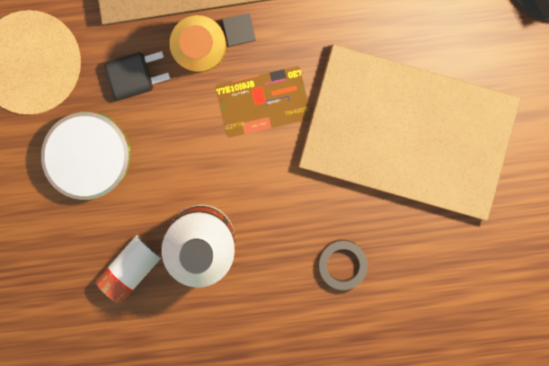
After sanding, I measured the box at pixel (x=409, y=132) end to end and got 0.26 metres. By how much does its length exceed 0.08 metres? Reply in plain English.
Going by the figure you gave, it's 0.18 metres.
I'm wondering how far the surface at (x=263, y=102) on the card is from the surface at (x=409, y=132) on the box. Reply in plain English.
As the crow flies, the surface at (x=409, y=132) on the box to the surface at (x=263, y=102) on the card is 0.2 metres.
